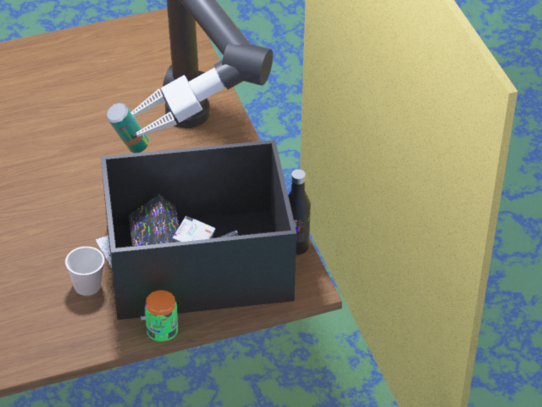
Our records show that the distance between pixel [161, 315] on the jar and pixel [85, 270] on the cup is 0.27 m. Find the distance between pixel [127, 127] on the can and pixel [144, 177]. It comes to 0.12 m.
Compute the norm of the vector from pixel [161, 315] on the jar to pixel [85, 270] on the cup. The answer is 0.27 m.
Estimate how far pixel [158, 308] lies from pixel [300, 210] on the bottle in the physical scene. It comes to 0.4 m.
